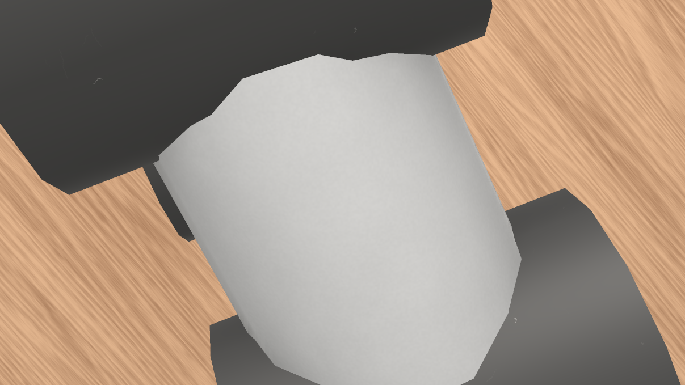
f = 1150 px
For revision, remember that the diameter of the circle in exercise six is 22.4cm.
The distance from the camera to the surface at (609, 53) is 58.9cm.
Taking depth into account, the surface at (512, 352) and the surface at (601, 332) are 2.1cm apart.
